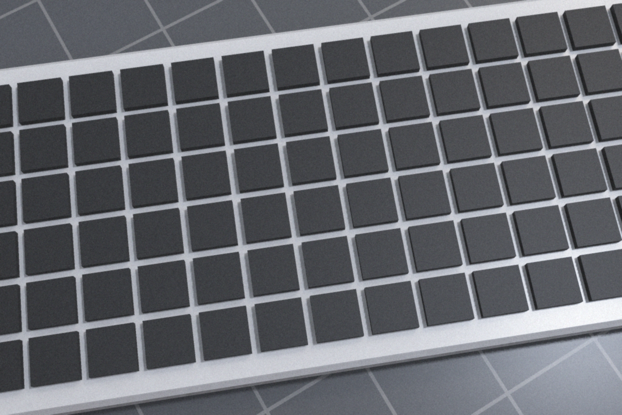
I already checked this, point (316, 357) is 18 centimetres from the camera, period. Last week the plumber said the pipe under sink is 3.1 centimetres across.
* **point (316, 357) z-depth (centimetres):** 18
